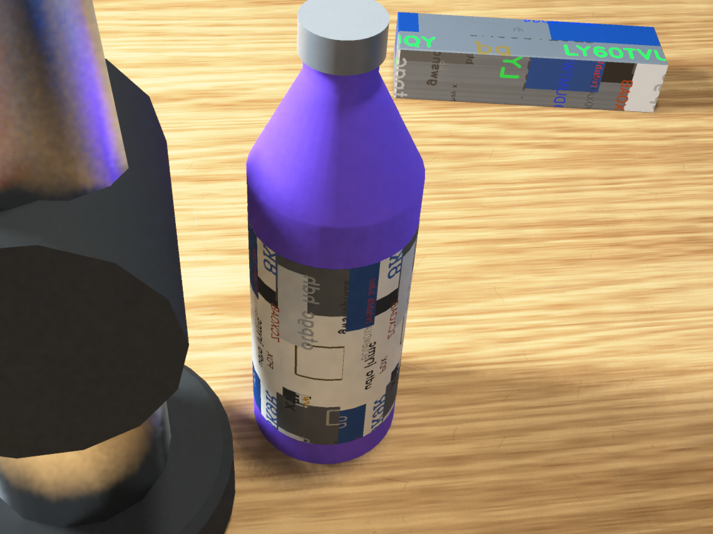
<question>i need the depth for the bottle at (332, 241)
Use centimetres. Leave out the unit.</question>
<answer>34</answer>
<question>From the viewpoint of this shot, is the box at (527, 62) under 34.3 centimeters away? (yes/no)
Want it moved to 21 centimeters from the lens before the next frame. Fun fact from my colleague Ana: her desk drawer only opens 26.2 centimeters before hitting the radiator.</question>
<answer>No.</answer>
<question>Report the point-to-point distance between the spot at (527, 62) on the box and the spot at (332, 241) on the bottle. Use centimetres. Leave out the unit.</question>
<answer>32.9</answer>
